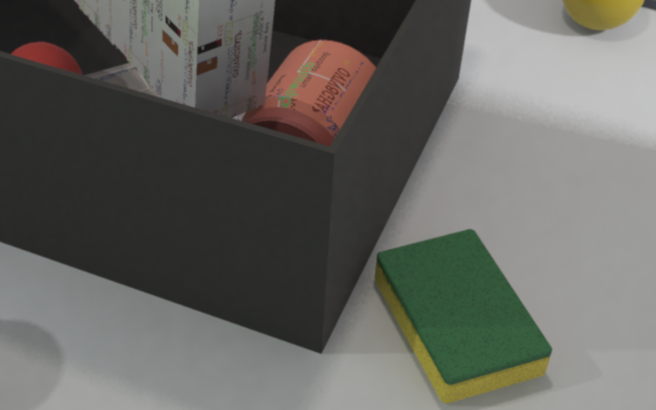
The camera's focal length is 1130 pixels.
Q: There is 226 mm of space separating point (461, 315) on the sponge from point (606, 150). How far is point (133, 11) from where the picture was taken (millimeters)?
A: 727 mm
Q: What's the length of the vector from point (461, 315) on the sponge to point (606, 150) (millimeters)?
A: 226 mm
